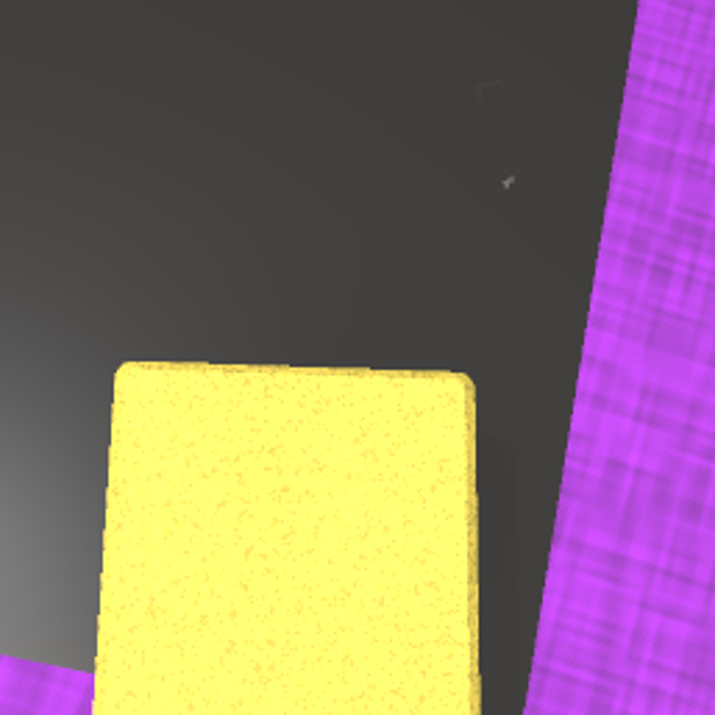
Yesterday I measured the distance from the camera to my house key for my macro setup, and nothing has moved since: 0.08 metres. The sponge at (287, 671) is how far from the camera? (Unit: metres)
0.14 metres

